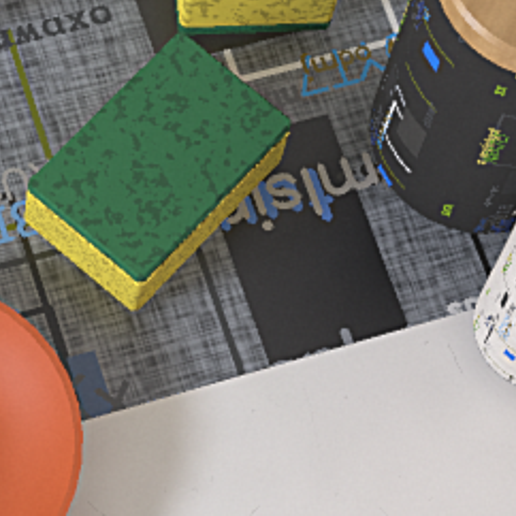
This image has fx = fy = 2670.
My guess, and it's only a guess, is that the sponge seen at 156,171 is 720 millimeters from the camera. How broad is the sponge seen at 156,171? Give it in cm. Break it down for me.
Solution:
Distance ≈ 102.8 cm
Endpoints: (98, 113), (217, 226)
Size in the image = √((217 − 98)² + (226 − 113)²) = 164 px
True size = distance × size in the image ÷ focal length = 102.8 × 164 ÷ 2670 = 6.3 cm
